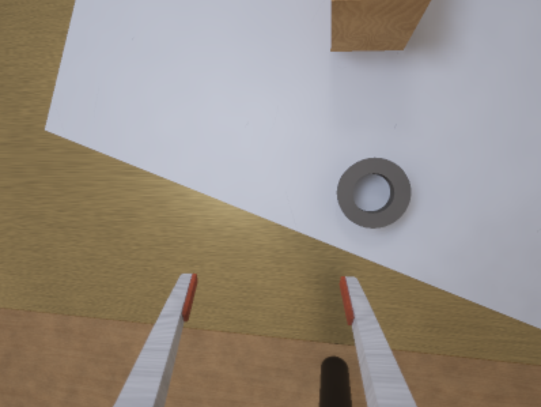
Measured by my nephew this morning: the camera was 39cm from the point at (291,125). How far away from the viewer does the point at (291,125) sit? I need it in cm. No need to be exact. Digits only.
39

